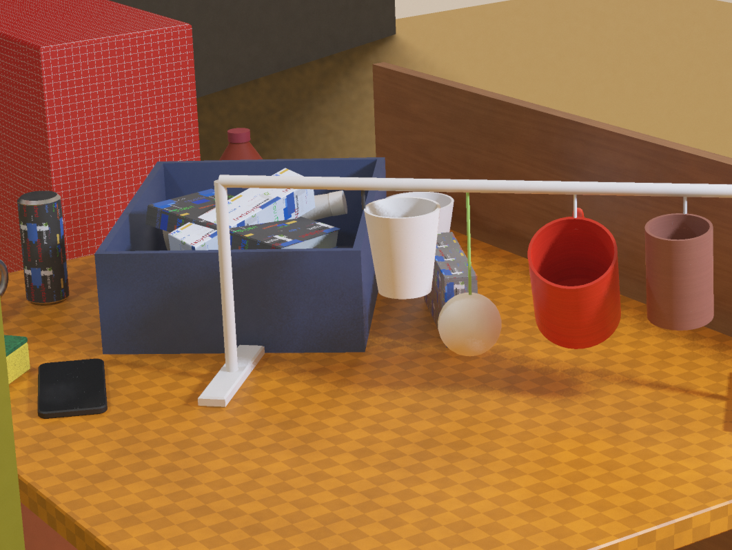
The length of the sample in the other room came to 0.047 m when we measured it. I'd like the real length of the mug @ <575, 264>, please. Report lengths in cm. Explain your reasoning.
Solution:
Distance from the camera: about 202.1 cm
Edges: (568, 216), (584, 348)
Size in the image = sqrt((584 - 568)^2 + (348 - 216)^2) = 133 px
Focal length: about 1970 px
Physical size = distance from the camera * size in the image / focal length = 202.1 * 133 / 1970 = 13.6 cm
